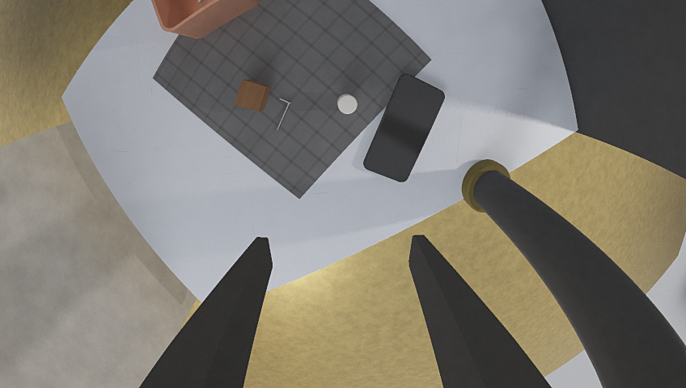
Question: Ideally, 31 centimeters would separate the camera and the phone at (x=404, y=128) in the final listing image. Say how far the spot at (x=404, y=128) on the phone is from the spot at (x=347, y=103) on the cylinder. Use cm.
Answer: It's about 9.4 centimeters.

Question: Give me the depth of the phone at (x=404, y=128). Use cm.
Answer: Estimated at 37.1 centimeters.

